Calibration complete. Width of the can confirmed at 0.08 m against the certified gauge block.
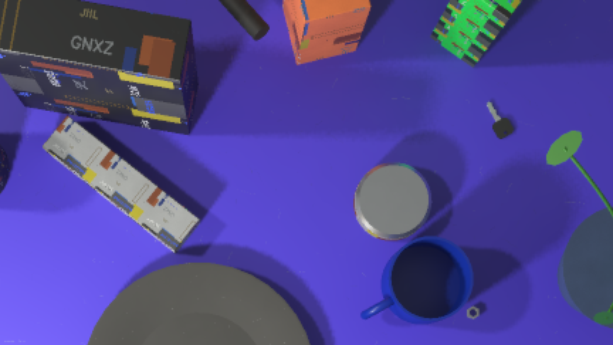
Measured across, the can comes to 0.08 m.
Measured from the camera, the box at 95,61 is 1.26 m away.
